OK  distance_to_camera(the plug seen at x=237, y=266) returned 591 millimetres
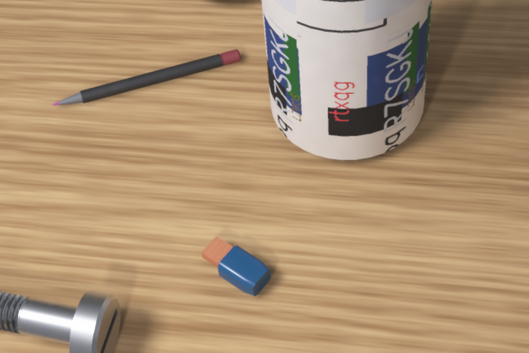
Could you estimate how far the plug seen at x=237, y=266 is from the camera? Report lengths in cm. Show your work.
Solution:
Distance from the camera: about 59.1 cm (as stated)
So the depth is 59.1 cm.
